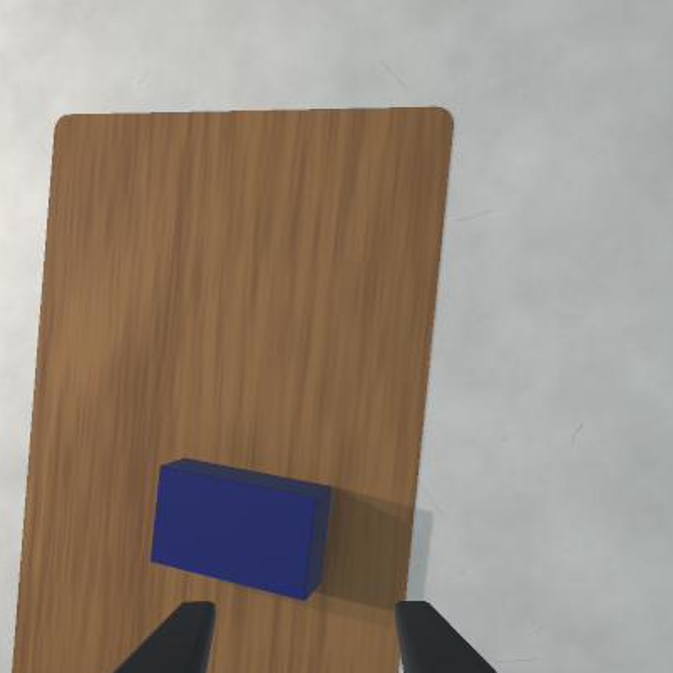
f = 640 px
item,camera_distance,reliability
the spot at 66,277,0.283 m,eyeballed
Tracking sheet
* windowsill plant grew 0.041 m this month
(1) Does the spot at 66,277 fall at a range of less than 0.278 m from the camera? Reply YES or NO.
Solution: NO
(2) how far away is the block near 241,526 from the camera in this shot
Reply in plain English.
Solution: It's 0.355 m away.
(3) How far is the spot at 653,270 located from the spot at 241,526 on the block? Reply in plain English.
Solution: Roughly 0.256 m in a straight line.
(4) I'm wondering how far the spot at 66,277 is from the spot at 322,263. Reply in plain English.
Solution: Close to 0.183 m.
